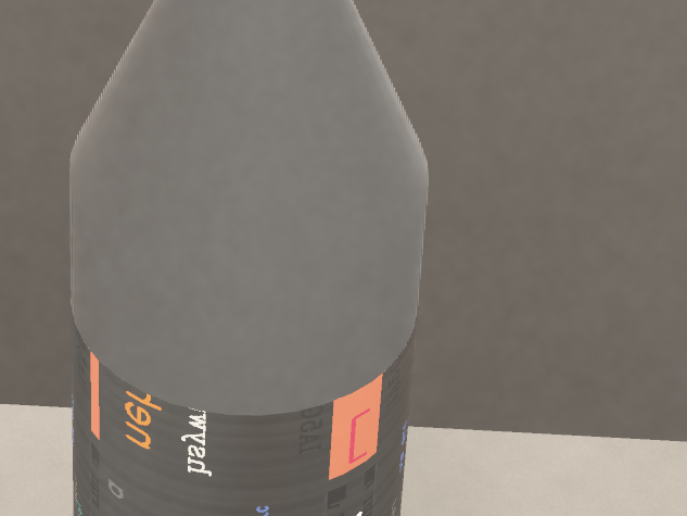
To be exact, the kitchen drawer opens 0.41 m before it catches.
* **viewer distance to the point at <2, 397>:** 1.214 m.
